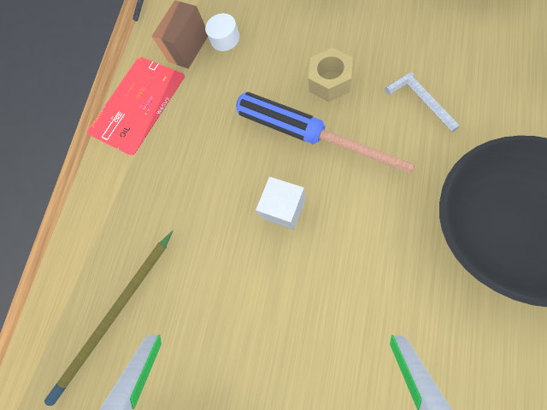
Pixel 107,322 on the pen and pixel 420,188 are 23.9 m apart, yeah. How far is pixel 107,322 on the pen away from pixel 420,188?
23.9 m can't be right. It looks like about 23.9 centimetres.
